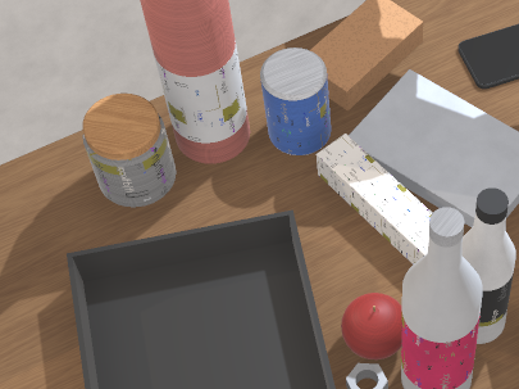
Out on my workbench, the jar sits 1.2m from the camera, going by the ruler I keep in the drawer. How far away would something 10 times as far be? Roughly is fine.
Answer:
12m
